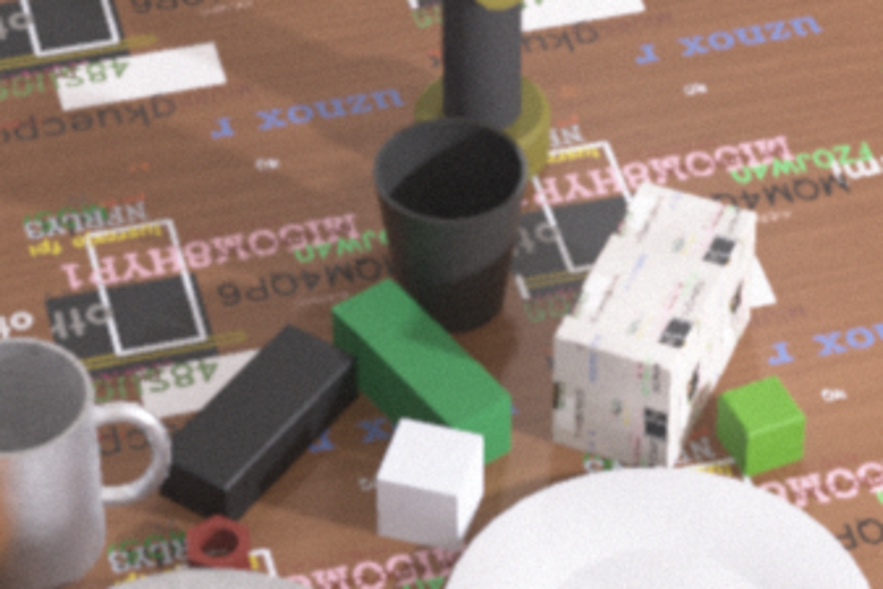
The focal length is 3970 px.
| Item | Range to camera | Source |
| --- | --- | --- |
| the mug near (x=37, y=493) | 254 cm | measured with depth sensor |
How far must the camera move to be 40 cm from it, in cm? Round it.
214
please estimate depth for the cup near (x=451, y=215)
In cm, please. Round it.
281
